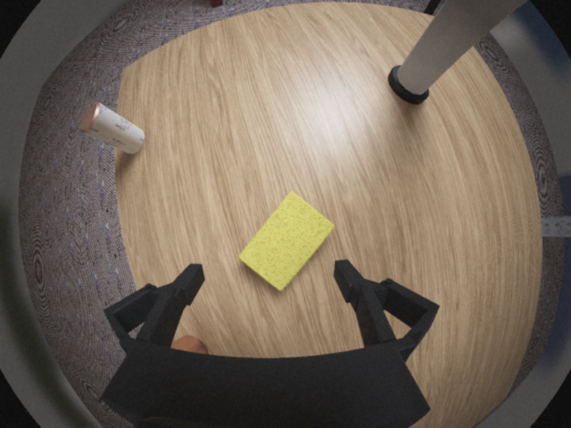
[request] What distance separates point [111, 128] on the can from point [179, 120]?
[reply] 0.128m
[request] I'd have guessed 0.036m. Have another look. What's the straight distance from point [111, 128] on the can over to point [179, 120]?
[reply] 0.128m
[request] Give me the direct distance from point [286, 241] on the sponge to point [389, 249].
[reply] 0.167m
